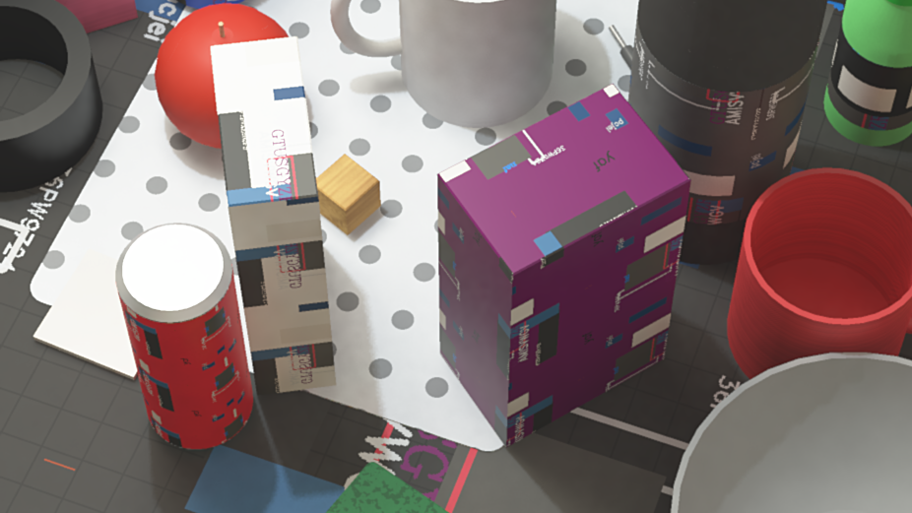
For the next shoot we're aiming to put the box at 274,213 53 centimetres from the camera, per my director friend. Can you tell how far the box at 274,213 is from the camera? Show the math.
Physical span ≈ 4.0 cm
Opposite edges: (229, 221), (319, 210)
Span in pixels = √((319 − 229)² + (221 − 210)²) = 91 px
Focal length ≈ 2300 px
Depth = focal length × physical span / span in pixels = 2300 × 4.0 / 91 = 101.1 cm
